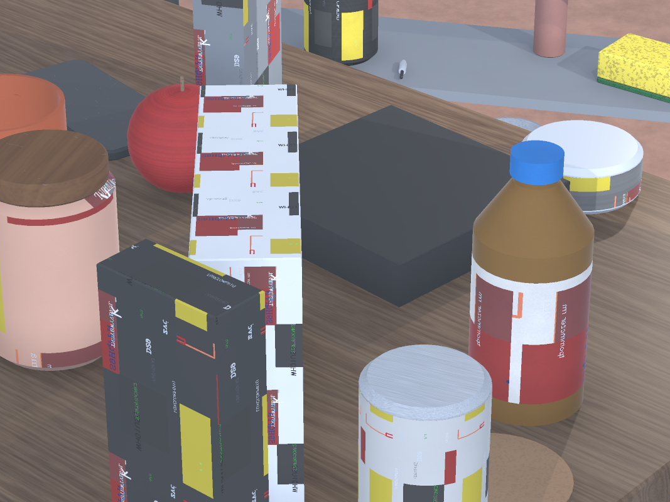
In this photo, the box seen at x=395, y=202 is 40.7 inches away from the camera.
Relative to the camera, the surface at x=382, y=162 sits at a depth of 42.2 inches.
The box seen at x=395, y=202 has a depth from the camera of 40.7 inches.
